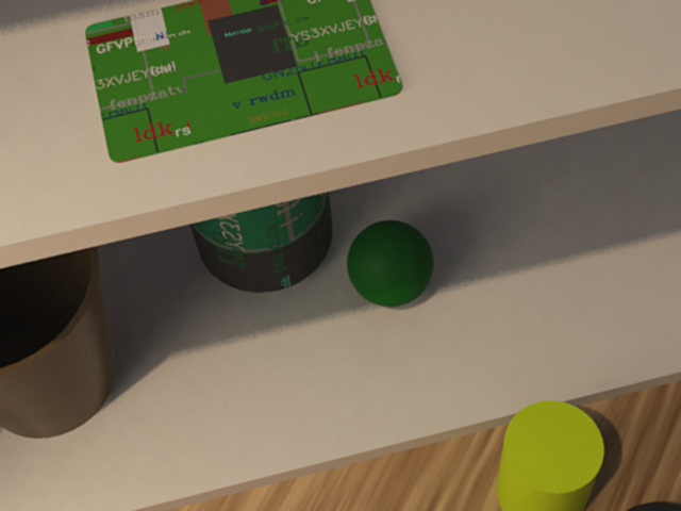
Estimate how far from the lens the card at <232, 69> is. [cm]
33.3 cm

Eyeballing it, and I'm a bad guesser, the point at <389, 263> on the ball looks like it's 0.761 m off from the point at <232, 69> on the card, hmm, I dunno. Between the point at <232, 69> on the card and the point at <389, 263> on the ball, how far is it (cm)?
18.3 cm

